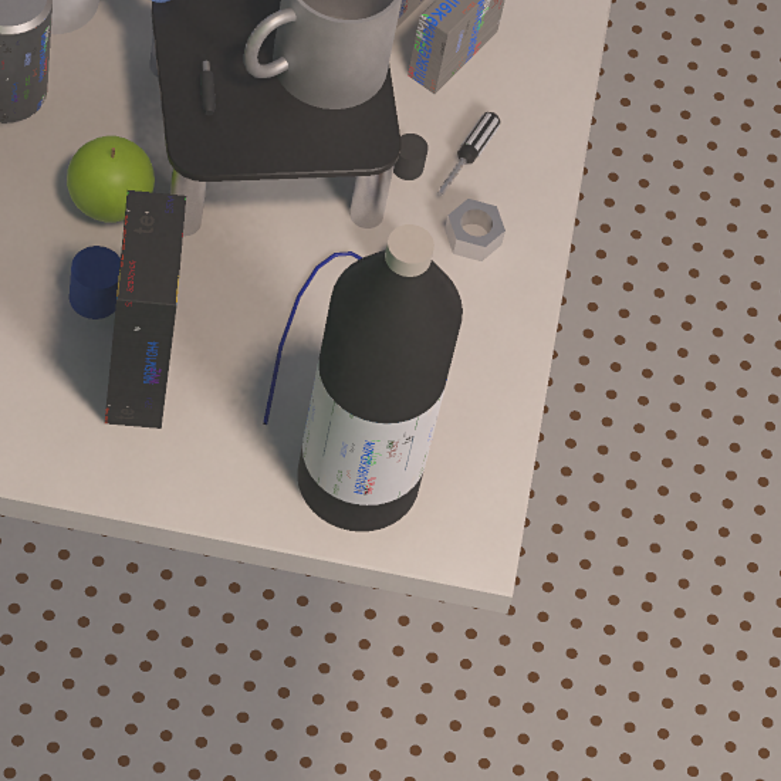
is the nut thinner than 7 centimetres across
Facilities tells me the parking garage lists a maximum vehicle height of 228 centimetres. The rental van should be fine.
yes
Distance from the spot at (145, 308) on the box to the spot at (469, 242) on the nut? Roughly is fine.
around 32 centimetres
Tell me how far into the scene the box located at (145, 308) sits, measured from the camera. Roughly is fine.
around 238 centimetres
